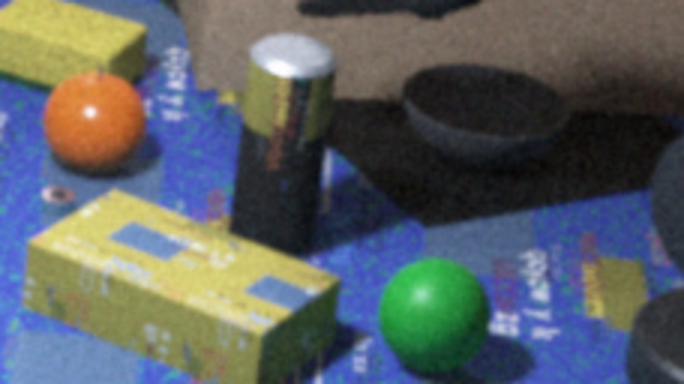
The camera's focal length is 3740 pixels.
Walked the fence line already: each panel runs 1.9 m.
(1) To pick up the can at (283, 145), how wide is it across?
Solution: Approximately 0.05 m
